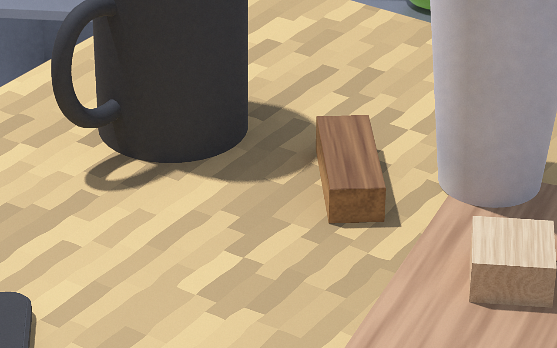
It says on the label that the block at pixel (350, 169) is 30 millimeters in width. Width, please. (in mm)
30 millimeters wide.
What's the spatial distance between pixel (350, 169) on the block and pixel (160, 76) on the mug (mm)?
It comes to 105 millimeters.
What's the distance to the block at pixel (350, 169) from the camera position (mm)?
815 millimeters from the camera.
